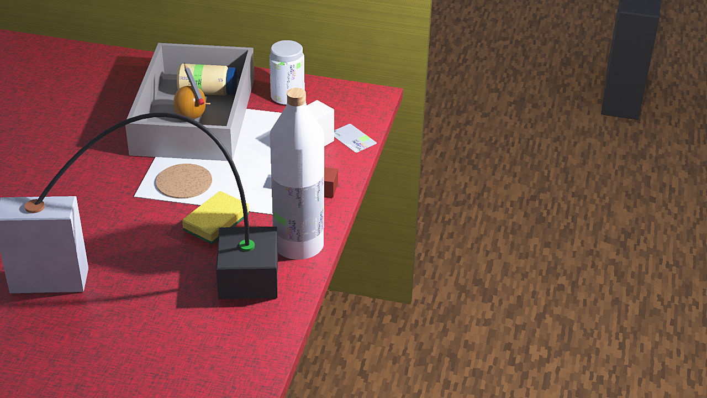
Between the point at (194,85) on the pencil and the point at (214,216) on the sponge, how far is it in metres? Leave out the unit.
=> 0.35
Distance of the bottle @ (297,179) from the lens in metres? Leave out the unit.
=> 1.83
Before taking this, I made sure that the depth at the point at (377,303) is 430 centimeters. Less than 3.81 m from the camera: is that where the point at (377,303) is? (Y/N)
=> N
